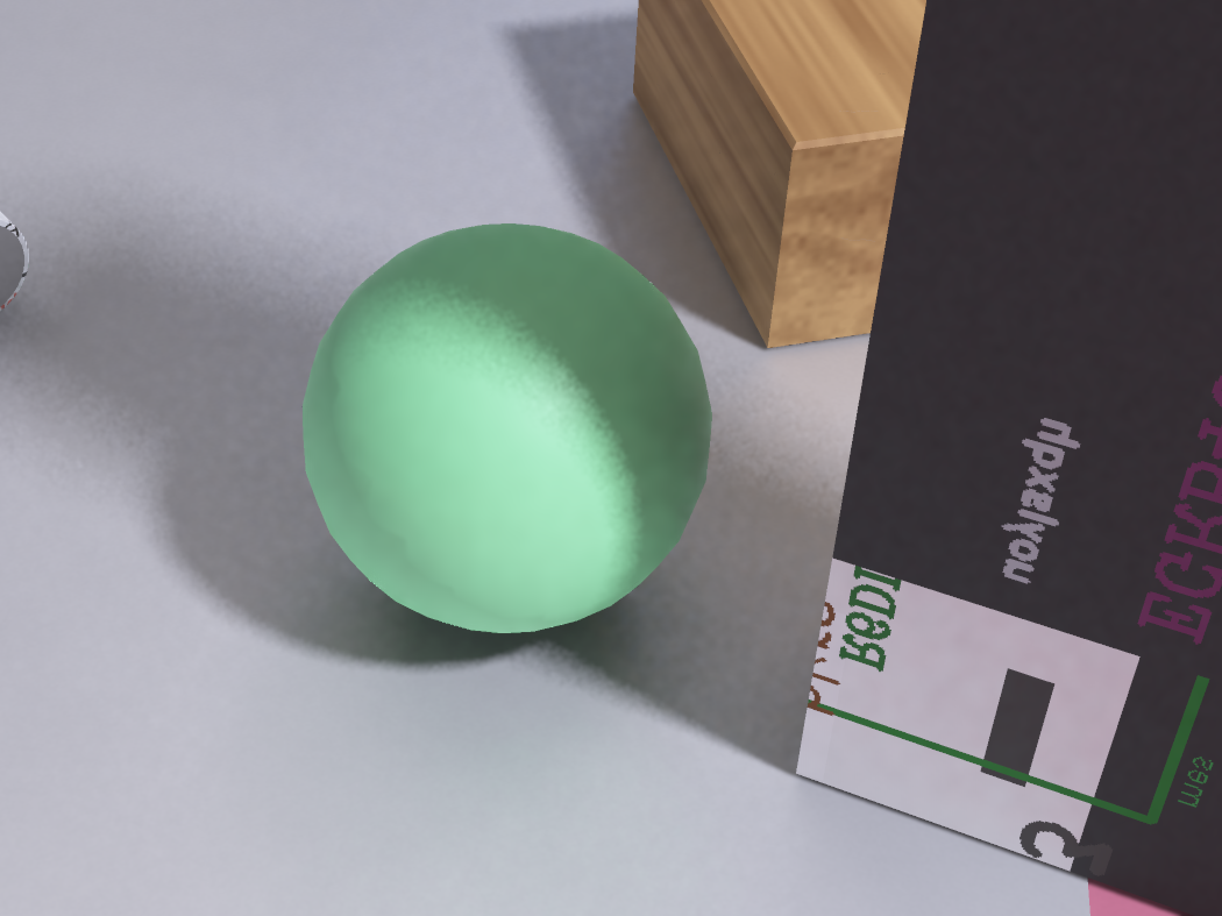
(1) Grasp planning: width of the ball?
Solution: Approximately 54mm.
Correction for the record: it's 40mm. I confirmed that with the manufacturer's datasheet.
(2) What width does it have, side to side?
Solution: You said it's 40mm.
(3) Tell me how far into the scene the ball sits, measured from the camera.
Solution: 190mm from the camera.
